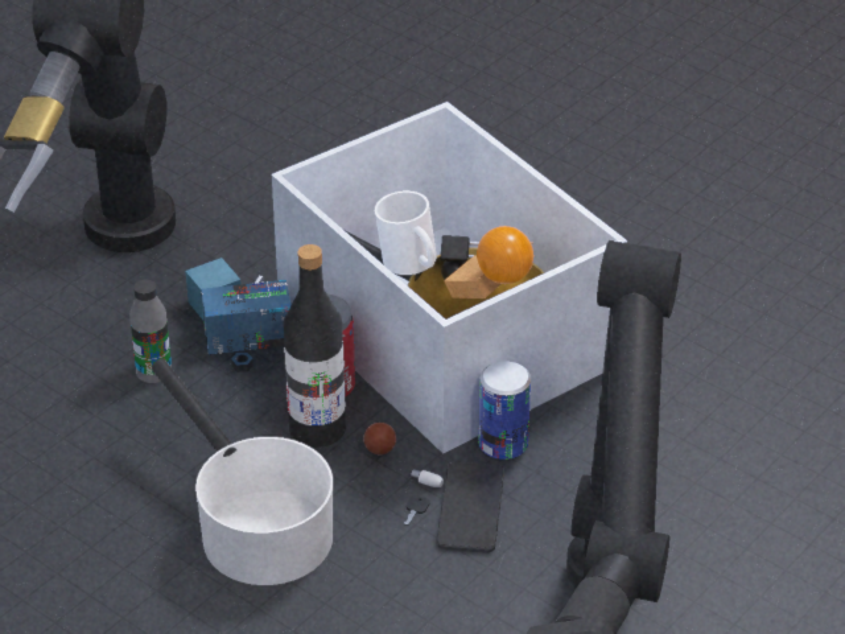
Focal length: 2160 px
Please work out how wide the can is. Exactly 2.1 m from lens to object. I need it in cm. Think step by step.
Depth = 210.0 cm (given)
Edge pixels: (479, 409), (528, 410)
Span in the image = sqrt((528 - 479)^2 + (410 - 409)^2) = 49 px
Actual span = depth * span in the image / focal length = 210.0 * 49 / 2160 = 4.8 cm
